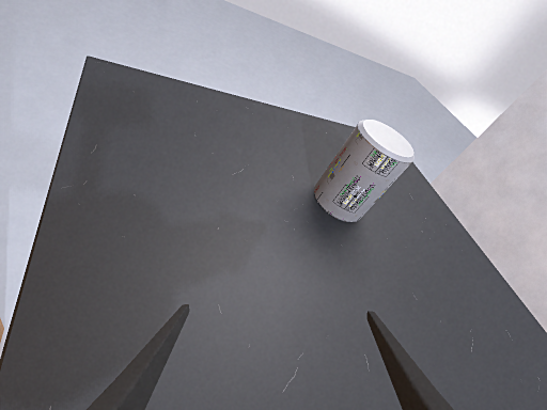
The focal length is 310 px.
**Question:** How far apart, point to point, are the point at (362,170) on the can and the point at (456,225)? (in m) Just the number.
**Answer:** 0.279

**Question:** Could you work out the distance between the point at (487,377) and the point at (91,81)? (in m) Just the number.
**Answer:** 0.552

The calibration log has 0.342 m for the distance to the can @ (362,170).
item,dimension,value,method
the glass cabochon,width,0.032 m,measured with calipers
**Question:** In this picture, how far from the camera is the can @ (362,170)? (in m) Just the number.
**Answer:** 0.342

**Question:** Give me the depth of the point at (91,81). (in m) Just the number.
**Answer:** 0.38

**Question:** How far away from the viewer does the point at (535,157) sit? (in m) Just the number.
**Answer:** 0.655

